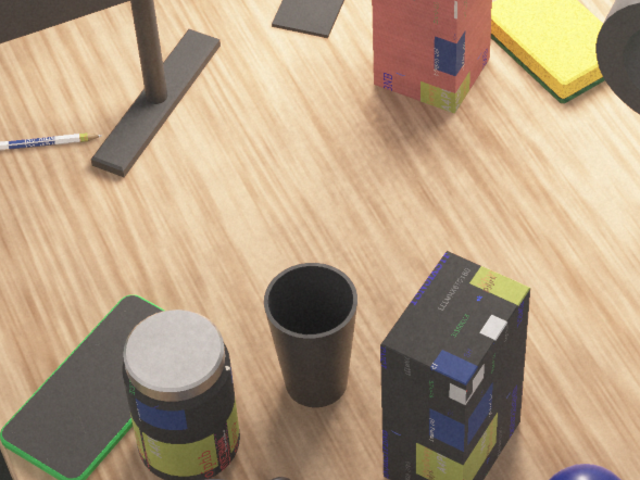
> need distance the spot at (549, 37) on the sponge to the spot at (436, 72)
0.11 m
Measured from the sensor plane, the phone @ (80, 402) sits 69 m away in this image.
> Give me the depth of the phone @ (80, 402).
It looks closer to 1.4 m, so I'd double-check that 69 m.
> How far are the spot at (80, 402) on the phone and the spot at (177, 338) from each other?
0.14 m
